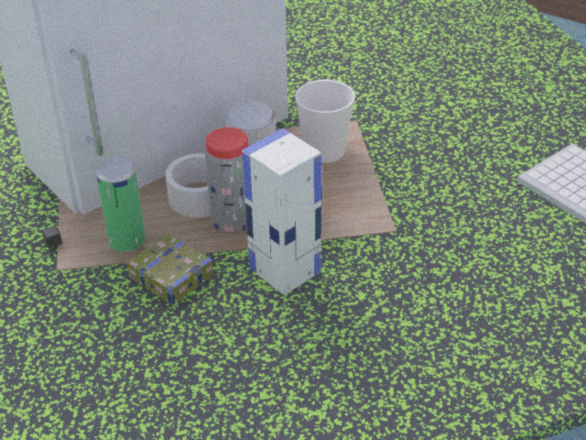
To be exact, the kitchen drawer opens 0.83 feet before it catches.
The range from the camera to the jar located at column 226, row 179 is 4.5 feet.
